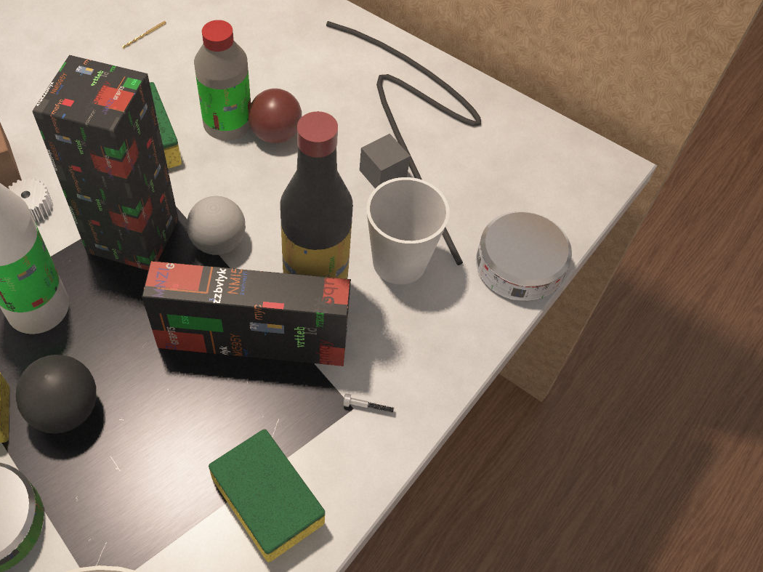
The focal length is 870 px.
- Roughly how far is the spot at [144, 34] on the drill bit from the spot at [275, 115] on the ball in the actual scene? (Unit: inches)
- 9.4 inches.
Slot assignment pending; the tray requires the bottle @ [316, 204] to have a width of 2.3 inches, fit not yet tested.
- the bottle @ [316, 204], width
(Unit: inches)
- 2.1 inches.
